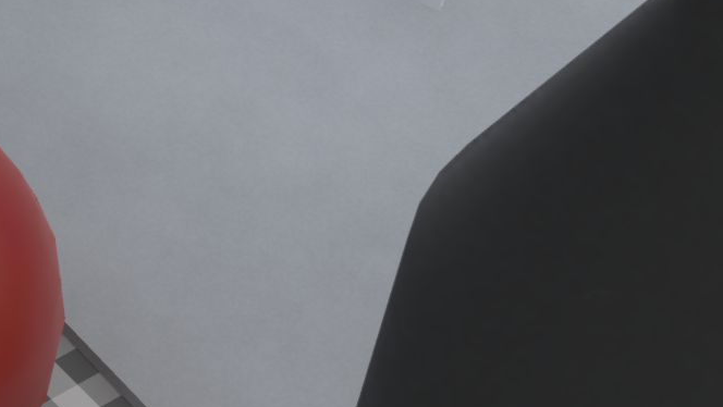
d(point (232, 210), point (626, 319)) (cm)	28.9
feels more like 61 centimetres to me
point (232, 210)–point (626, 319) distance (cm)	28.9
